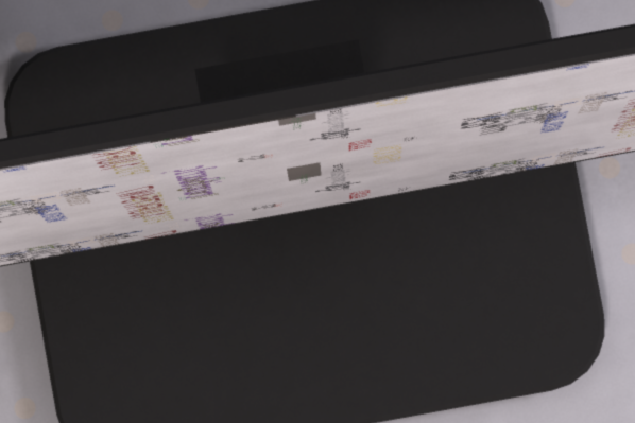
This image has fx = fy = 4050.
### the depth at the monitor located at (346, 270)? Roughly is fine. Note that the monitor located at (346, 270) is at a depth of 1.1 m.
1.1 m

